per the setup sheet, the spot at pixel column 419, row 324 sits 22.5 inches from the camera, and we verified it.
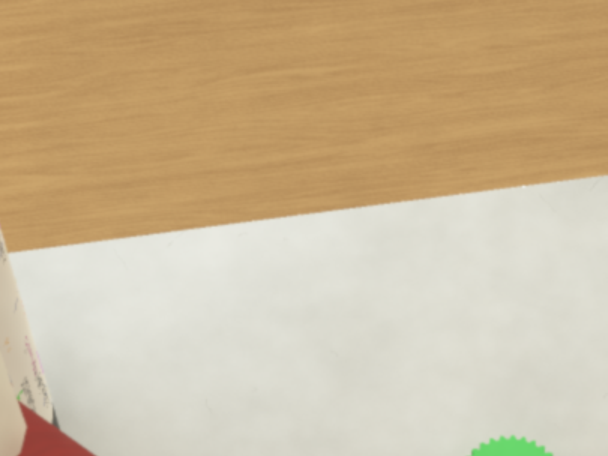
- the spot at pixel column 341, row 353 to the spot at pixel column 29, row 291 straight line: 4.4 inches.
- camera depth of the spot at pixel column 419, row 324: 22.5 inches.
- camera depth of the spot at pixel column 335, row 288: 23 inches.
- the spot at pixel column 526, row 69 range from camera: 56.8 inches.
